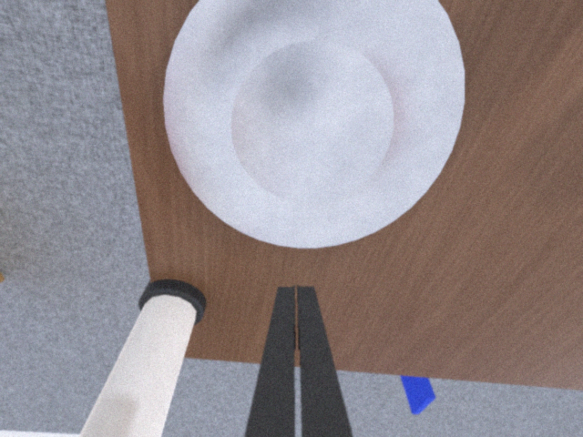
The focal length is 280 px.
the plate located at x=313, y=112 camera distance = 25.9 centimeters
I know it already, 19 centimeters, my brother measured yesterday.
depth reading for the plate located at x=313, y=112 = 19 centimeters
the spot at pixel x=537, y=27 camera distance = 16.6 centimeters
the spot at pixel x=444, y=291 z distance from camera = 30.1 centimeters
